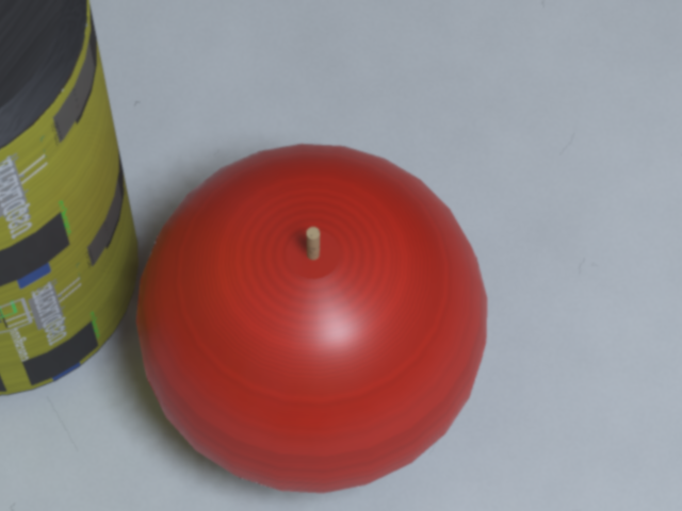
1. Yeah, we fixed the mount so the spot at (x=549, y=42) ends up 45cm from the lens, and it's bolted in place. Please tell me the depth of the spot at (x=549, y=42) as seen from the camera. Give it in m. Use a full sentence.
The distance between the lens and the spot at (x=549, y=42) is 0.45 m.
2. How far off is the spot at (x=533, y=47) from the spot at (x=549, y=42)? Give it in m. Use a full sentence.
Measured point to point, the spot at (x=549, y=42) and the spot at (x=533, y=47) are 0.004 m apart.
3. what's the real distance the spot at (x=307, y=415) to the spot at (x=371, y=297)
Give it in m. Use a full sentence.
The Euclidean distance from the spot at (x=307, y=415) to the spot at (x=371, y=297) measures 0.025 m.
